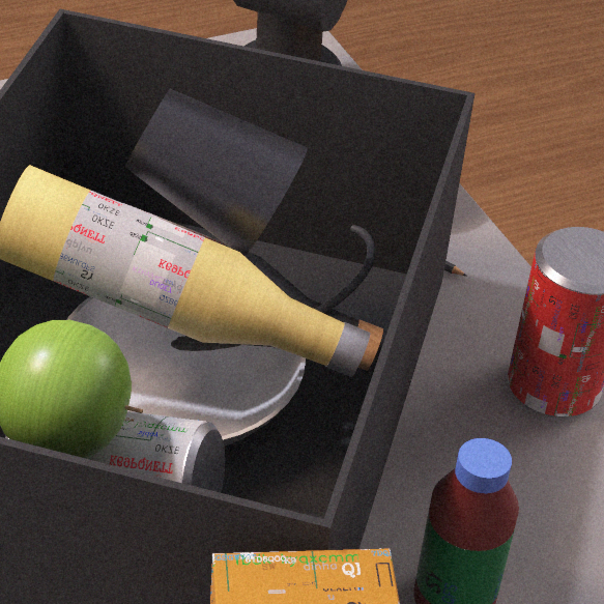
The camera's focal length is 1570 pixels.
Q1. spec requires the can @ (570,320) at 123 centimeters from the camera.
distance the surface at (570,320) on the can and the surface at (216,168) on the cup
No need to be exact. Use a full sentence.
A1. The straight-line distance between the surface at (570,320) on the can and the surface at (216,168) on the cup is 25 centimeters.

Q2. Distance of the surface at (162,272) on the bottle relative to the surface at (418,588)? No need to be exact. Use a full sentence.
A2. The Euclidean distance from the surface at (162,272) on the bottle to the surface at (418,588) measures 25 centimeters.

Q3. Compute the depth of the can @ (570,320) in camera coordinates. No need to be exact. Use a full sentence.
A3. The z-distance from the camera to the can @ (570,320) is 102 centimeters.

